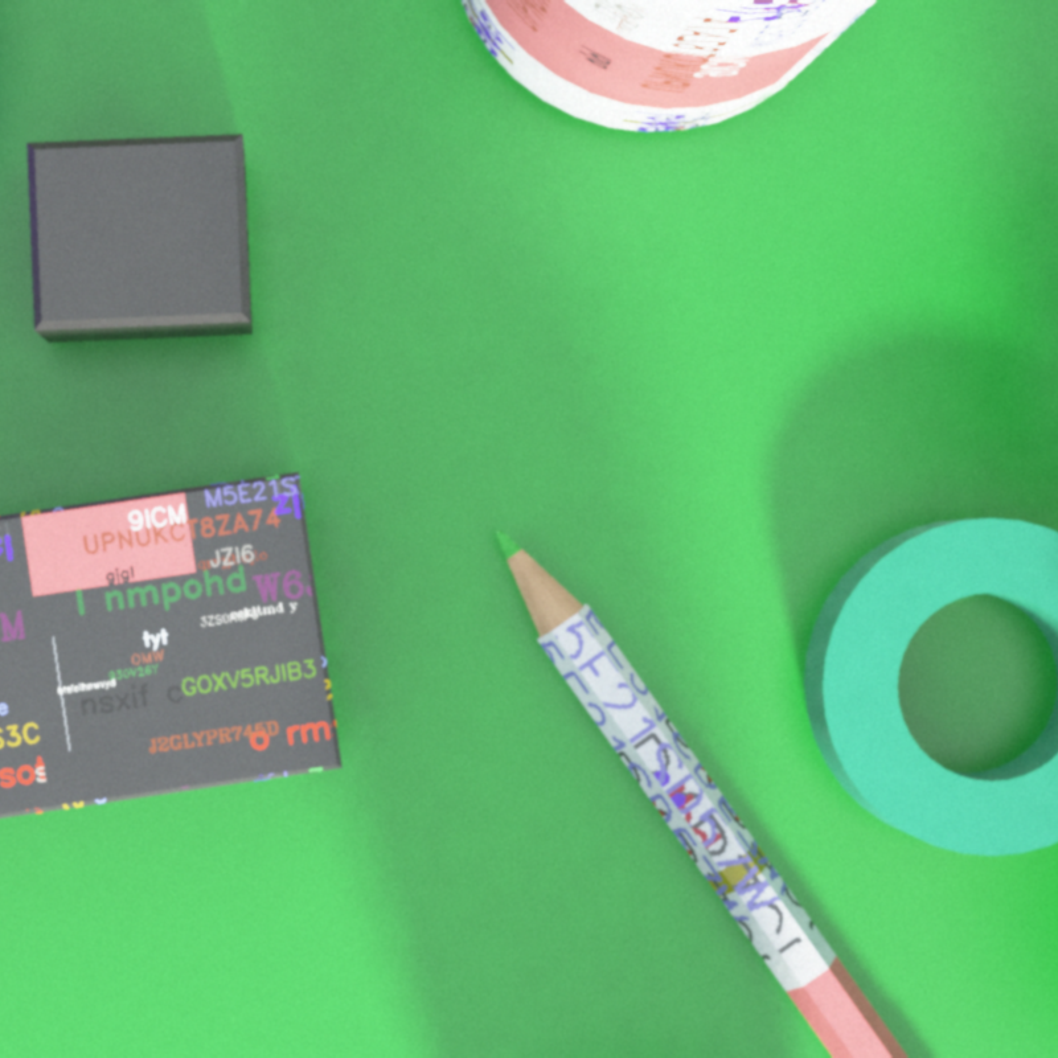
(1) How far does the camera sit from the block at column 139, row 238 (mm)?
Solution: ~506 mm
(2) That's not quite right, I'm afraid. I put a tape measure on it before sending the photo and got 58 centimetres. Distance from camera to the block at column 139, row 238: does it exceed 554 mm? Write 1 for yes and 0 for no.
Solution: 1
